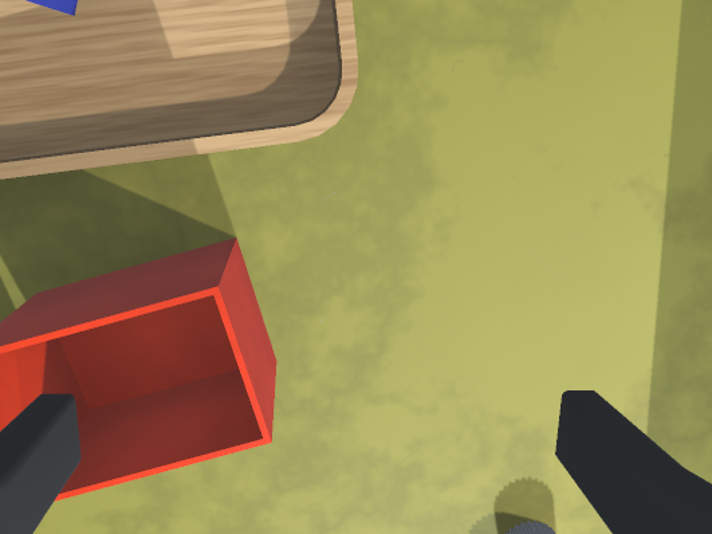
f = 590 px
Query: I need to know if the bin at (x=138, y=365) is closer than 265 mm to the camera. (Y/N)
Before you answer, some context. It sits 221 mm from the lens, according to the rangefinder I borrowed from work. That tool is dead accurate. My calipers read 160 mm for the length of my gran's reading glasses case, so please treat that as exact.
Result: Y
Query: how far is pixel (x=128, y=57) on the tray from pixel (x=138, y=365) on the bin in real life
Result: Approximately 111 mm
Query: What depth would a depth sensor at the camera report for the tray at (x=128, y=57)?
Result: Approximately 189 mm
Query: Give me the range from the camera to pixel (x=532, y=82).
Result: Approximately 207 mm
